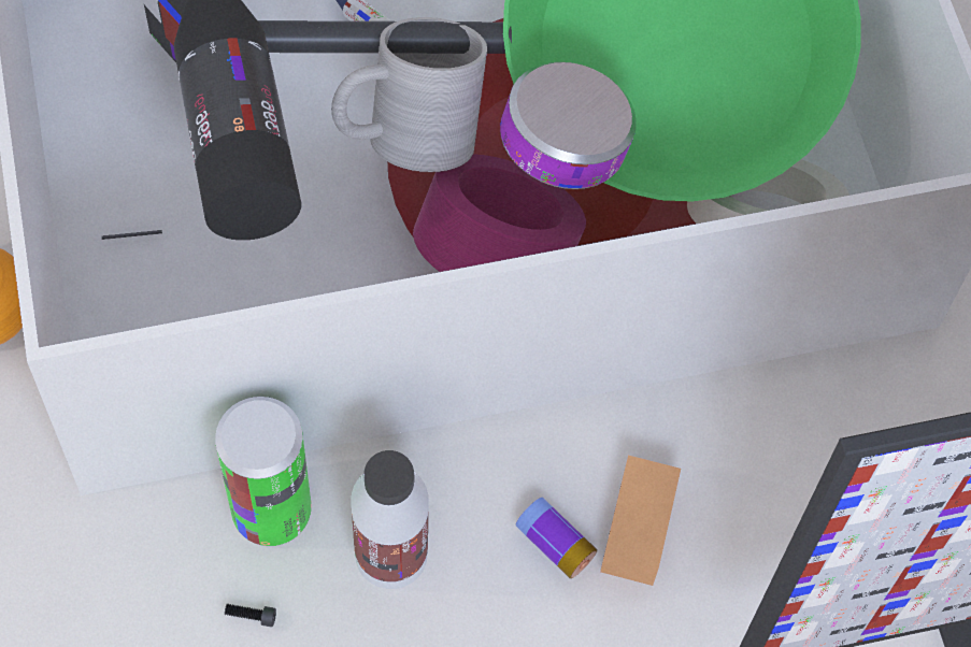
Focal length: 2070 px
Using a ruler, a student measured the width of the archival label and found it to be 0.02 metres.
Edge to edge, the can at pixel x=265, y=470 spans 0.05 metres.
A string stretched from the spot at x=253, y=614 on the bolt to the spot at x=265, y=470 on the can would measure 0.13 metres.
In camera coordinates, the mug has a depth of 1.35 metres.
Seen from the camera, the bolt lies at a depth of 1.33 metres.
